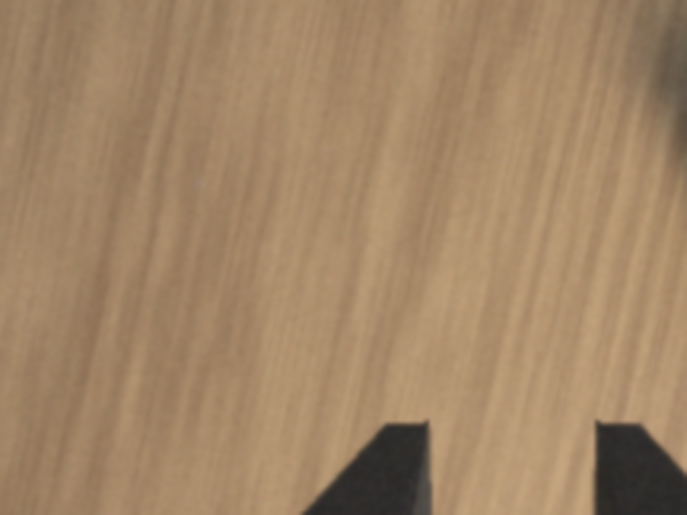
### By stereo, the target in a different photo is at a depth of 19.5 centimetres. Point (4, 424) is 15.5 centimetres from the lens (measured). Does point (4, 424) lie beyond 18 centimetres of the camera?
no

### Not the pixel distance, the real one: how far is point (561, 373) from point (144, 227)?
7.3 centimetres

